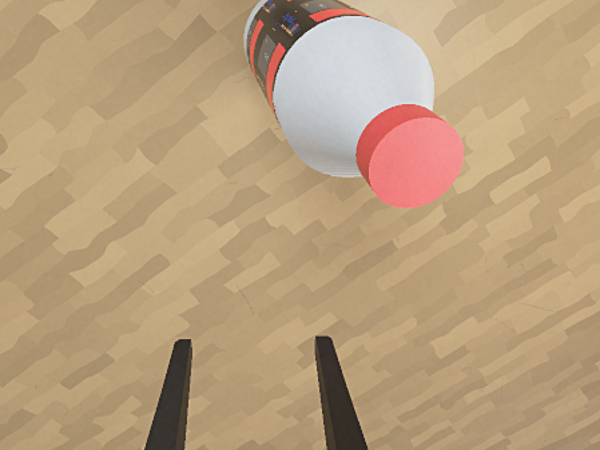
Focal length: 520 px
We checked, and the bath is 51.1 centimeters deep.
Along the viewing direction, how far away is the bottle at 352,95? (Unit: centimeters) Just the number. 17.6
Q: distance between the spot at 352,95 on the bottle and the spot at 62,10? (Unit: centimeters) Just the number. 20.1
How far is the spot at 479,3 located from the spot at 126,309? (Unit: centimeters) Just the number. 32.8
